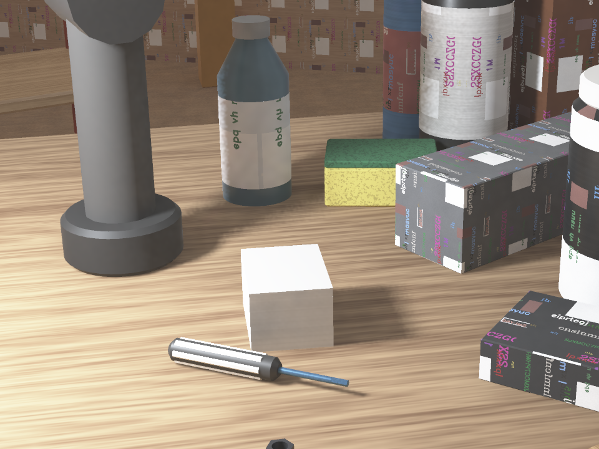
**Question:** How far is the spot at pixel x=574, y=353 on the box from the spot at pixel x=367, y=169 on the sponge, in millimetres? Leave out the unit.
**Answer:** 311

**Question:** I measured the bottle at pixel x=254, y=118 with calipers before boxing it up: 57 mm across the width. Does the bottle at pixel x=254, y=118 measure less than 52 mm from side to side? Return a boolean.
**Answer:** false

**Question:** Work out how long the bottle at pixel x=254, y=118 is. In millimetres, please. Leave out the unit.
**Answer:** 153

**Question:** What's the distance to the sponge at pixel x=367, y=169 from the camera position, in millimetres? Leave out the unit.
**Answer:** 892

